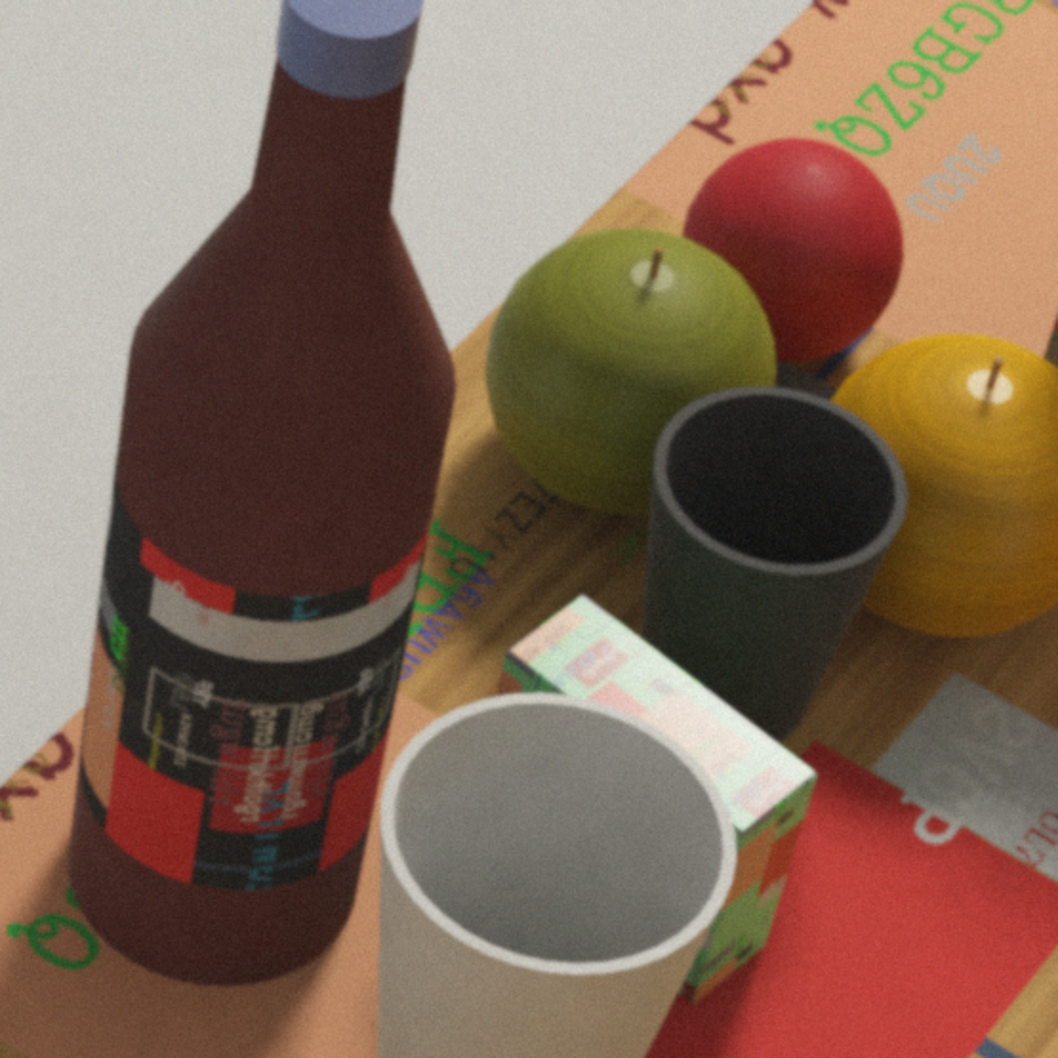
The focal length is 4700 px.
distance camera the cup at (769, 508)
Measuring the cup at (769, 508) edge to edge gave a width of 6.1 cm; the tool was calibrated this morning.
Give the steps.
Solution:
True span = 6.1 cm, as given
Opposite edges: (652, 495), (861, 601)
Apparent span = sqrt((861 - 652)**2 + (601 - 495)**2) = 234 px
Distance = focal length * true span / apparent span = 4700 * 6.1 / 234 = 122.5 cm
